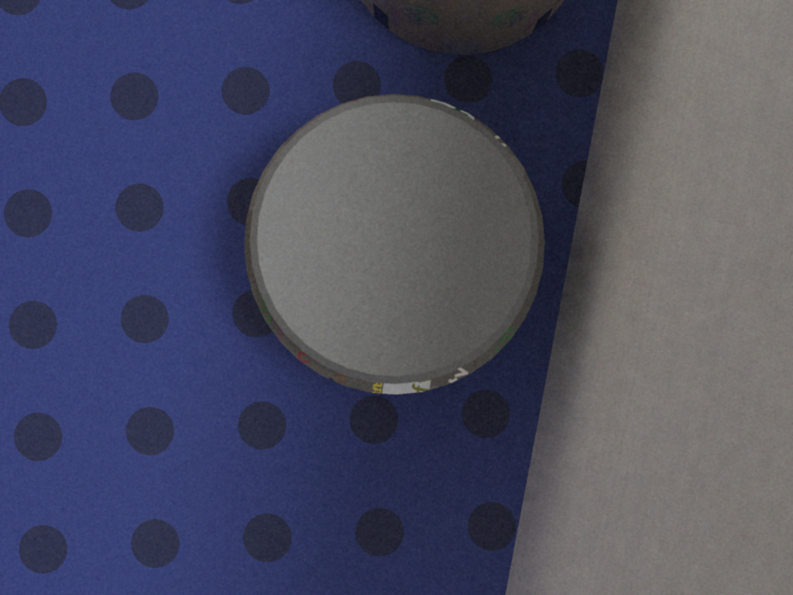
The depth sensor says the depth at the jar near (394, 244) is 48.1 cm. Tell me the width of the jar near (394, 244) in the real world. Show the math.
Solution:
Distance: about 48.1 cm (from the question)
Edges: (288, 138), (500, 350)
Size in the image = sqrt((500 - 288)^2 + (350 - 138)^2) = 300 px
Focal length: about 1610 px
Actual size = distance * size in the image / focal length = 48.1 * 300 / 1610 = 9.0 cm
